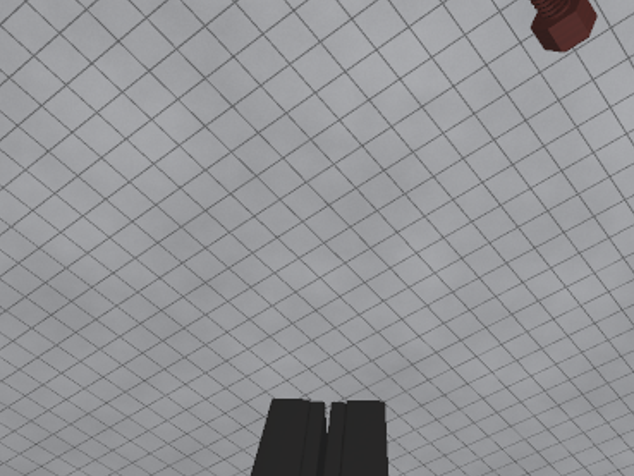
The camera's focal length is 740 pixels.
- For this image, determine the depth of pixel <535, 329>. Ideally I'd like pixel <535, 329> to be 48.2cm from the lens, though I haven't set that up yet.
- About 36.1cm
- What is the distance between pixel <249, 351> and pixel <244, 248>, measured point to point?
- About 6.8cm
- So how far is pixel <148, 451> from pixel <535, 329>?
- About 23.4cm
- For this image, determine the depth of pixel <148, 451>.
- About 44.1cm
